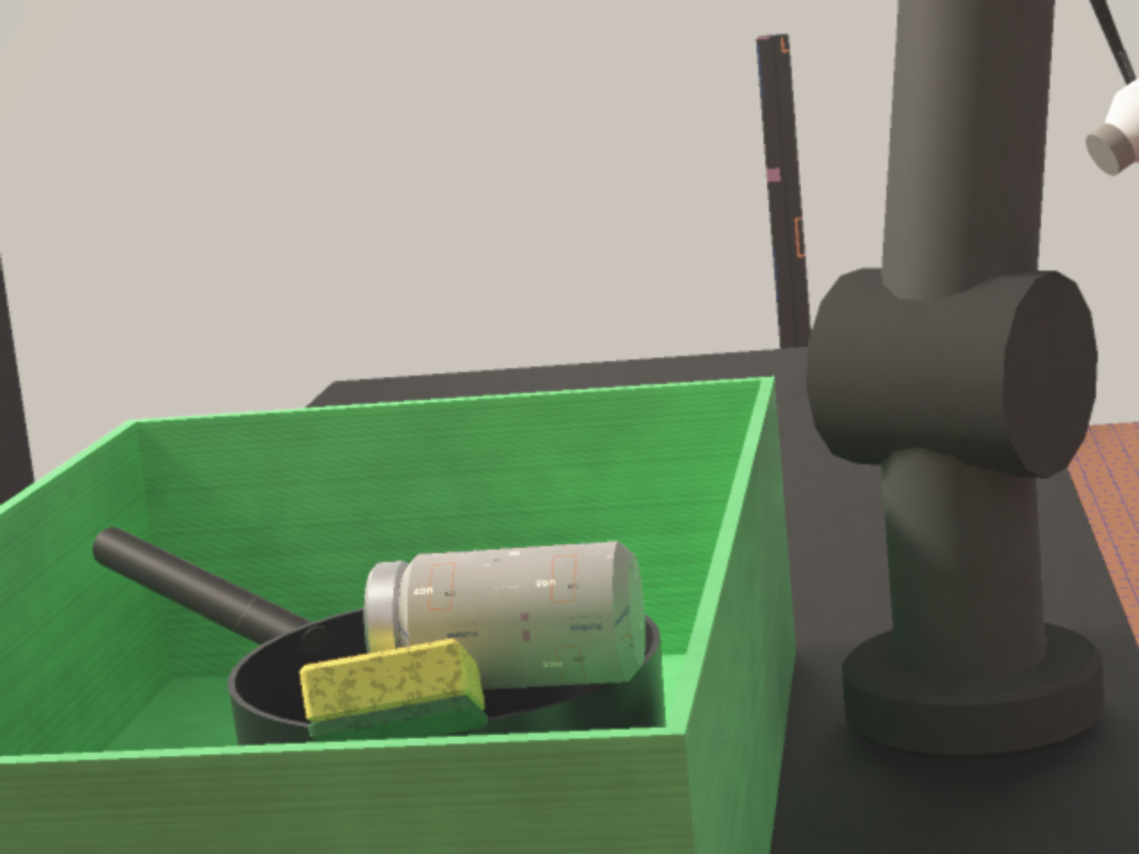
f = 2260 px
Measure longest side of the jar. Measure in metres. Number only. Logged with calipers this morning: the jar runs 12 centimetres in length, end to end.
0.12
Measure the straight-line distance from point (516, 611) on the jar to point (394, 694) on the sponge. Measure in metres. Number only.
0.113
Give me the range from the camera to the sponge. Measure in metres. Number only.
0.855
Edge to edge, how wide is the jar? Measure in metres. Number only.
0.059
